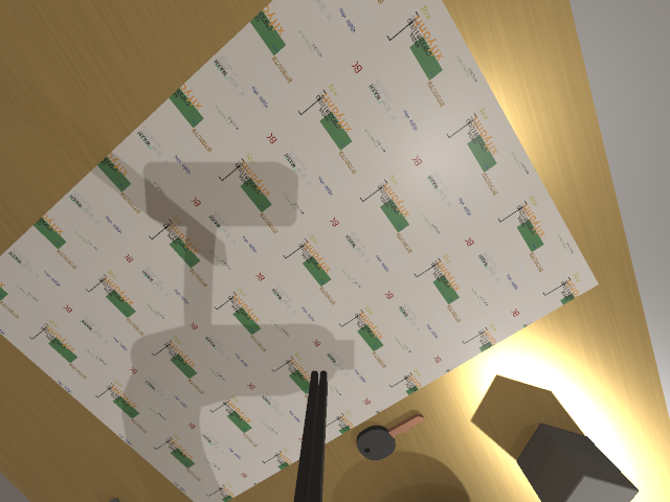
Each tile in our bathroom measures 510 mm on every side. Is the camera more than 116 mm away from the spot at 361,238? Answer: yes
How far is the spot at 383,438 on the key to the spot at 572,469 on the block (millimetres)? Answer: 102 mm
